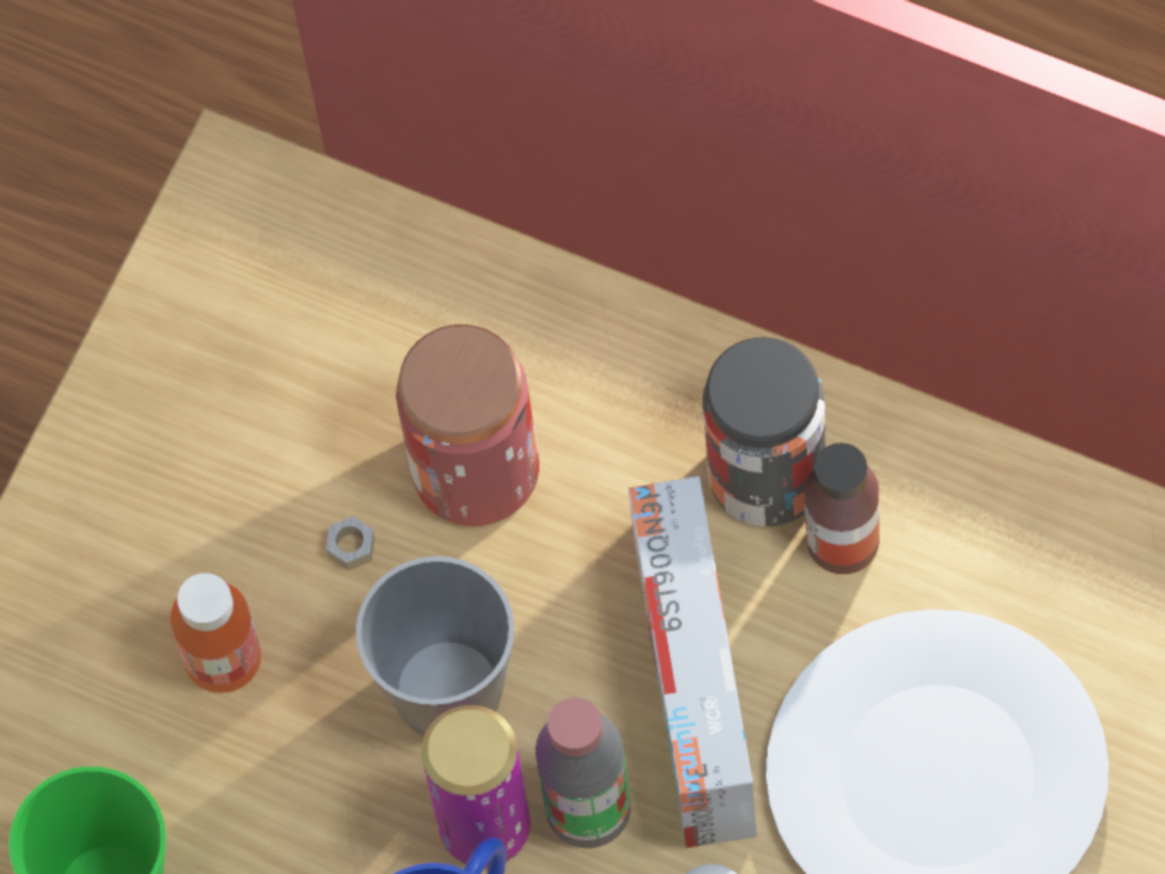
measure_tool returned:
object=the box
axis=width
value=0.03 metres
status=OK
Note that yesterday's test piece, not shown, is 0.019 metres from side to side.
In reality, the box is 0.03 metres wide.
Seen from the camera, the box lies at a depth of 2.42 metres.
